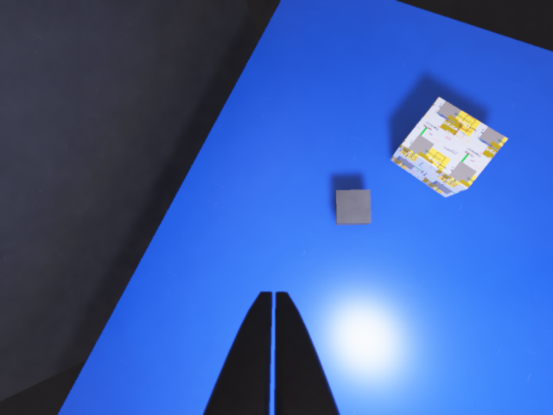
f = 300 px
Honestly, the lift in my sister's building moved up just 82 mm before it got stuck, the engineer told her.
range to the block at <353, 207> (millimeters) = 418
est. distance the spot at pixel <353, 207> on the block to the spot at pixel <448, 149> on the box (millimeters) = 137
